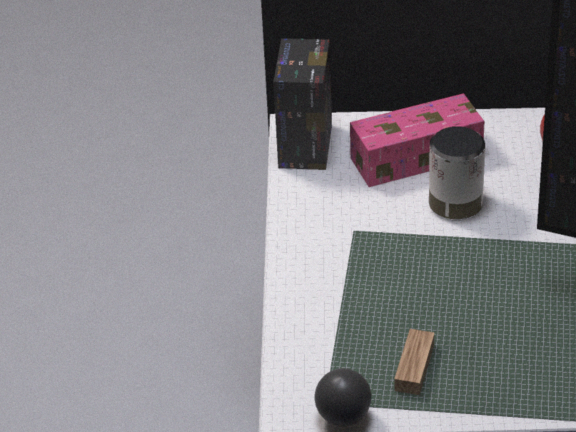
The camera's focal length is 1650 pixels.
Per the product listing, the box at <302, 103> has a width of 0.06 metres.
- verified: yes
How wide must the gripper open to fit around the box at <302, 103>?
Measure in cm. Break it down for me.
Real span: about 6.0 cm, as given
There's nothing to calculate: the width is 6.0 cm.
